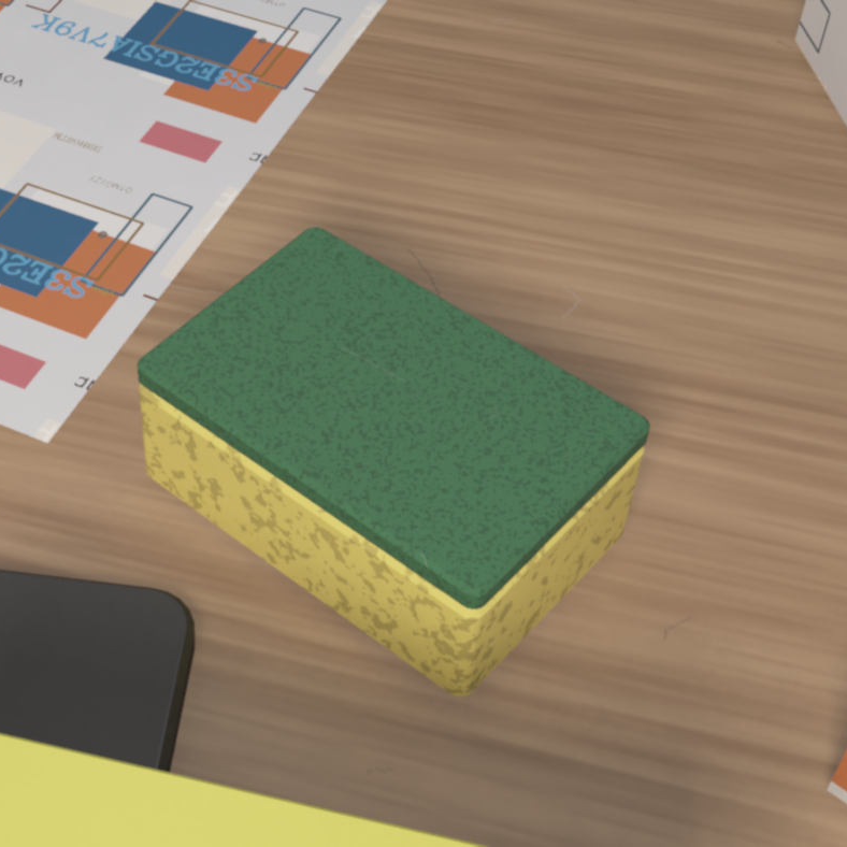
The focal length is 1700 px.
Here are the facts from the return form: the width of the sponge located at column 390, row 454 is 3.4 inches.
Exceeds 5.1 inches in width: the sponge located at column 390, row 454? no
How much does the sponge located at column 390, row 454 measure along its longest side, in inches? 4.9
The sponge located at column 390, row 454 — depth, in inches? 17.1
